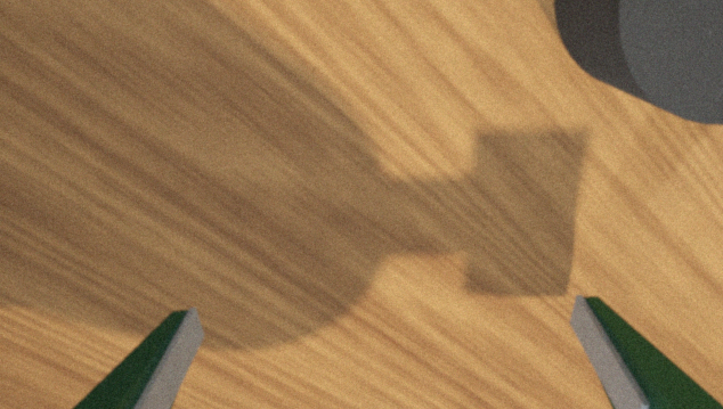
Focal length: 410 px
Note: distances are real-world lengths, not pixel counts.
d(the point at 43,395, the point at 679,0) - 0.217 m
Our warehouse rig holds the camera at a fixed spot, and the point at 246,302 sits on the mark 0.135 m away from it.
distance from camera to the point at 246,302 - 0.135 m
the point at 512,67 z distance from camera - 0.095 m
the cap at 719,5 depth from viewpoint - 0.061 m
